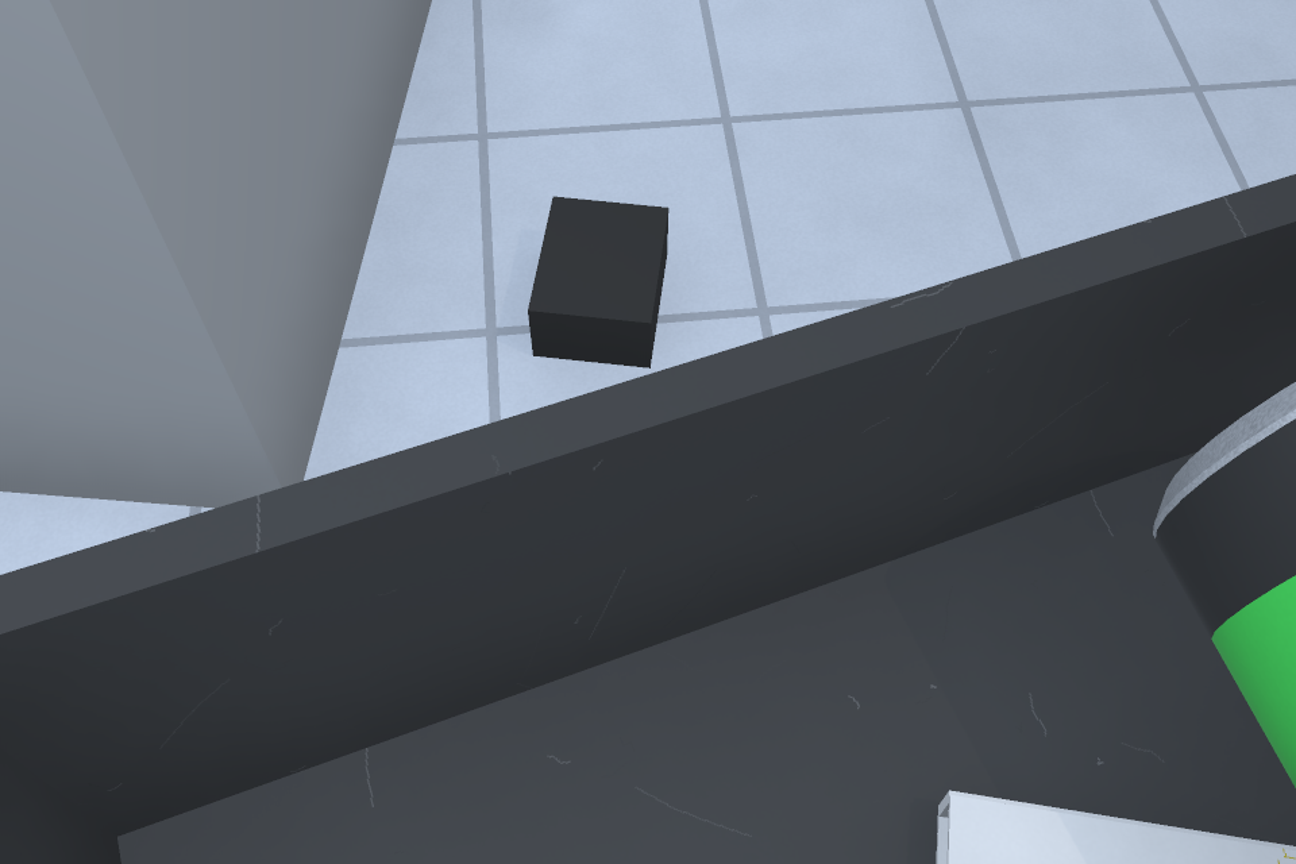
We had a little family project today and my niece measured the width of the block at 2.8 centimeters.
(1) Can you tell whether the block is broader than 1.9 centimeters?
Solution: Yes.
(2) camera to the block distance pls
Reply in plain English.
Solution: Depth: 27.5 centimeters.
